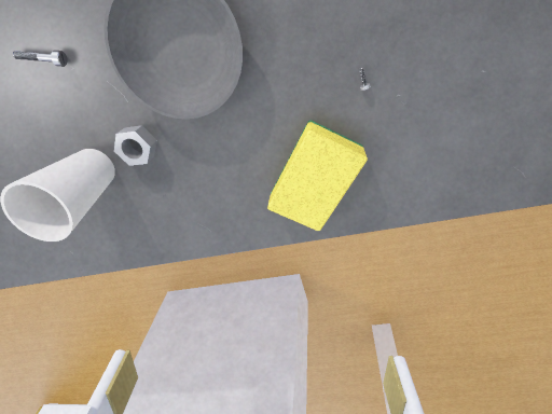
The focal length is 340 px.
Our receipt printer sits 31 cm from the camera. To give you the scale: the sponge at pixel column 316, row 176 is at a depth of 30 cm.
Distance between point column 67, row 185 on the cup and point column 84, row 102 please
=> approximately 8.7 cm
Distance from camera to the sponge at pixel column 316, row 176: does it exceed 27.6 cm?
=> yes
